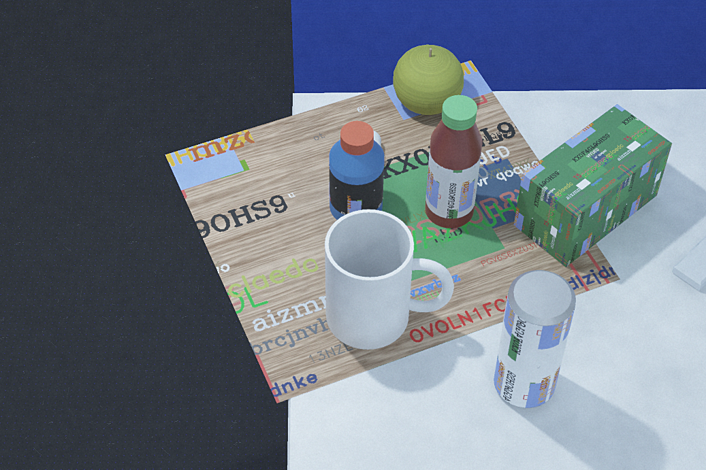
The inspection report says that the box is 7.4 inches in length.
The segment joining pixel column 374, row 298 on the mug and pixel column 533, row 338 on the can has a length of 6.9 inches.
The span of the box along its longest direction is 7.4 inches.
